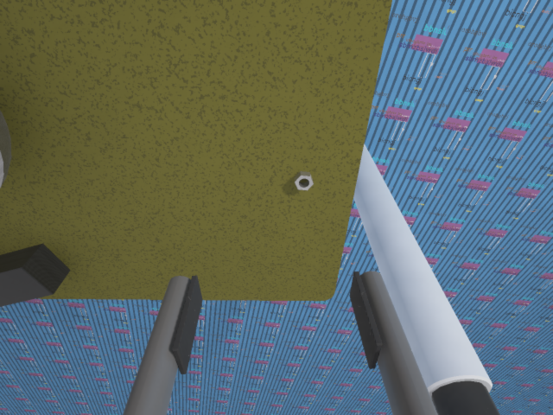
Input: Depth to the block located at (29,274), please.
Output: 266 mm
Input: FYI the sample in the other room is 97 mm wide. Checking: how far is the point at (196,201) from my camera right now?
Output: 258 mm
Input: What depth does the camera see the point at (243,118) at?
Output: 216 mm
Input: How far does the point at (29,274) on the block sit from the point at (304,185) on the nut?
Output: 247 mm
